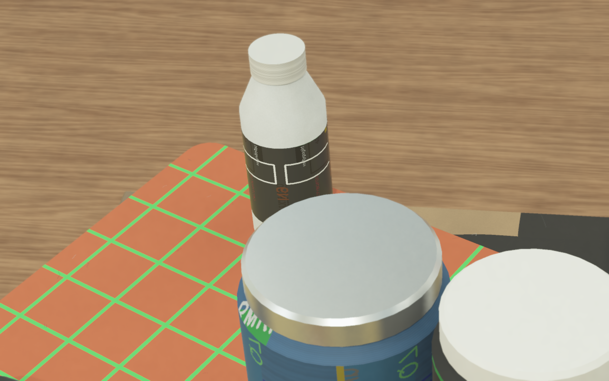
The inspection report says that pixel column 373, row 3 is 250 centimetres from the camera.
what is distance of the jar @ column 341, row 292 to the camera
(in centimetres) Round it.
The camera is 55 centimetres from the jar @ column 341, row 292.
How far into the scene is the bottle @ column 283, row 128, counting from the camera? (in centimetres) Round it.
It's 74 centimetres away.
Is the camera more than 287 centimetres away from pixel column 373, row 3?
no
